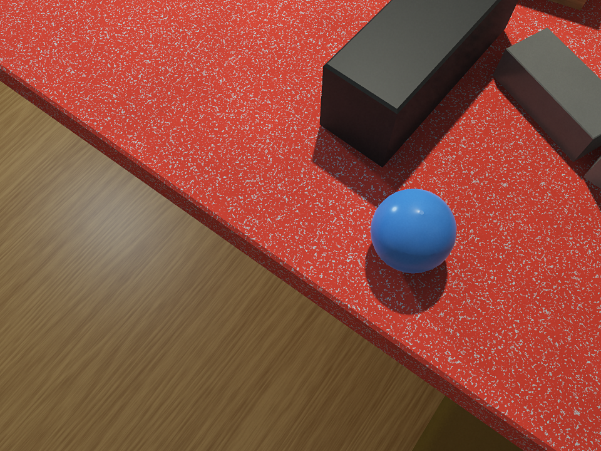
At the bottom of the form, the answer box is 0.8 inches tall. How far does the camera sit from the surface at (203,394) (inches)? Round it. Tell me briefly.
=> Looks like 46 inches.
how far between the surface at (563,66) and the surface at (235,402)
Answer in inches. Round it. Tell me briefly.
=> Close to 39 inches.
